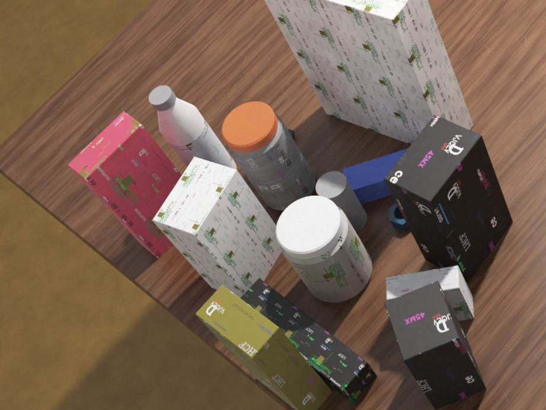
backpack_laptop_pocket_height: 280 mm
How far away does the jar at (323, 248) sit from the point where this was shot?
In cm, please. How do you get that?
True span ~ 8.1 cm
Edges: (294, 269), (353, 229)
Span in pixels = sqrt((353 - 294)**2 + (269 - 229)**2) = 71 px
Focal length ~ 1080 px
Distance = focal length * true span / span in pixels = 1080 * 8.1 / 71 = 123.2 cm
